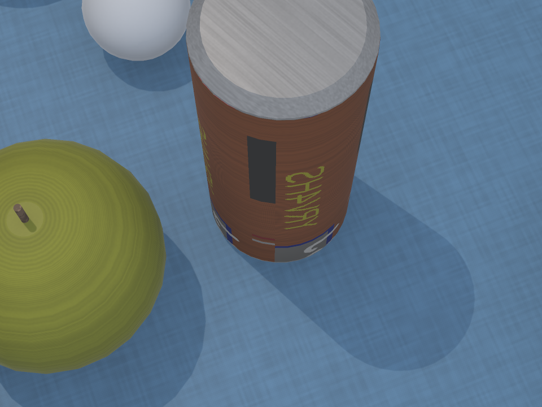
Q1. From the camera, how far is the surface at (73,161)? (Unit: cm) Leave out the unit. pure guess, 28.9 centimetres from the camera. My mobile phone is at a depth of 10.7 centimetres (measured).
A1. 33.4

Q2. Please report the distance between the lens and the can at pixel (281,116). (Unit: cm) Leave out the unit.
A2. 27

